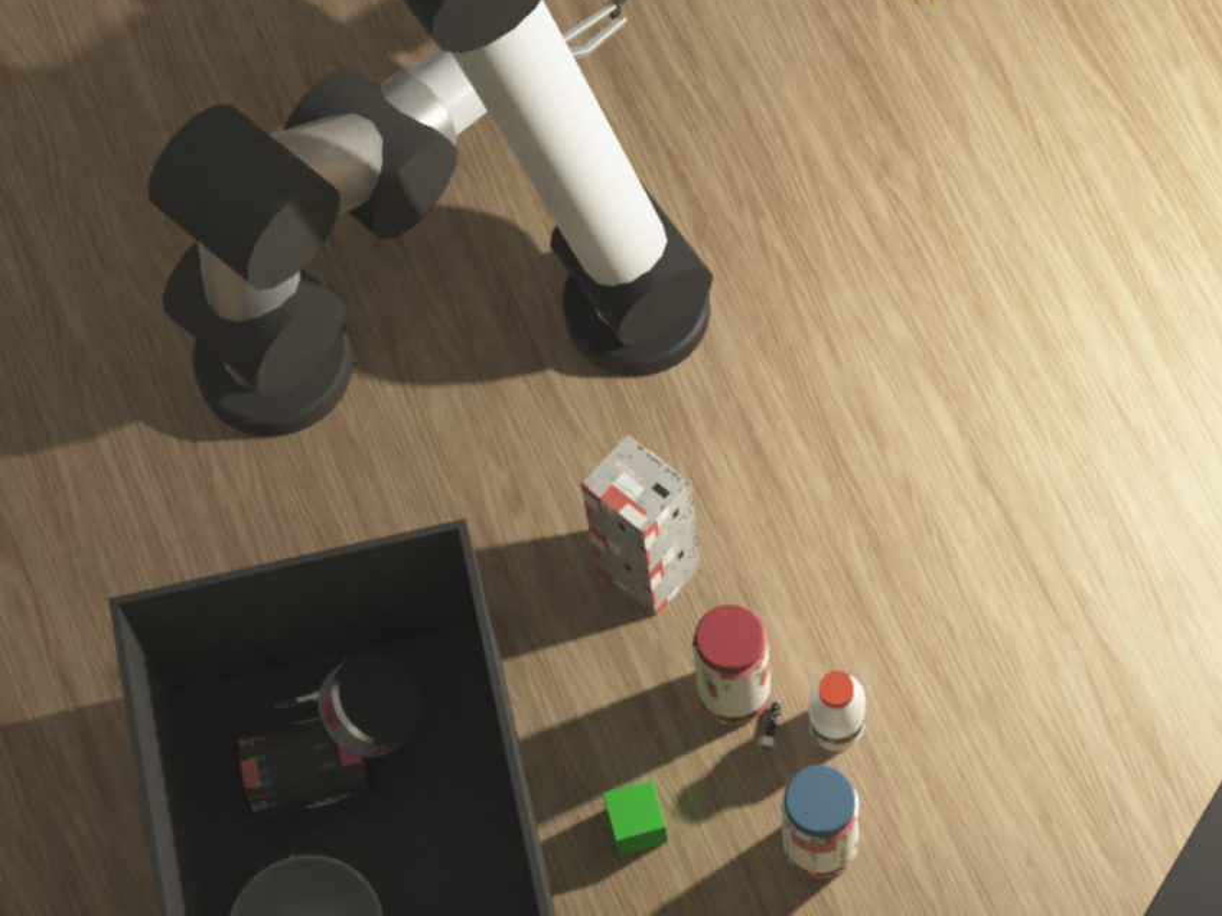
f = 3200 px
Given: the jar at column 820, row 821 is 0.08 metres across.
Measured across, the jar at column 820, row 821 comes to 0.08 metres.
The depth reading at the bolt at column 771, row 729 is 3.61 metres.
